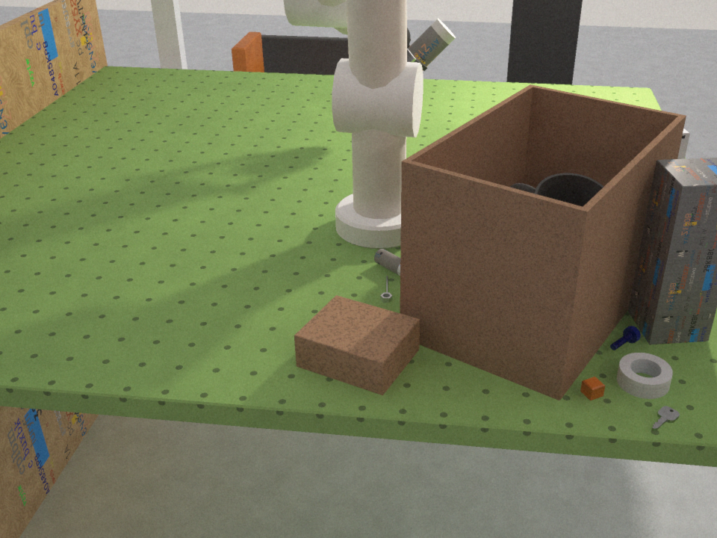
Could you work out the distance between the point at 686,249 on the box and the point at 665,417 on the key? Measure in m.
0.181 metres.
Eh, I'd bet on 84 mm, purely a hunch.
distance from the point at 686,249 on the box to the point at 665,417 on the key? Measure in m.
0.181 metres.
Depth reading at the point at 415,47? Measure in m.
1.338 metres.
